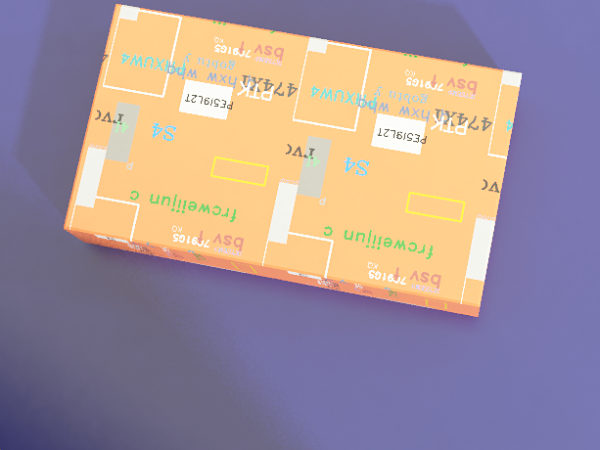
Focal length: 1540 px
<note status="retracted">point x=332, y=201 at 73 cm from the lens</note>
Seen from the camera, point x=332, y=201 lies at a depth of 51 cm.
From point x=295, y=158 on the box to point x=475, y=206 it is 6 cm.
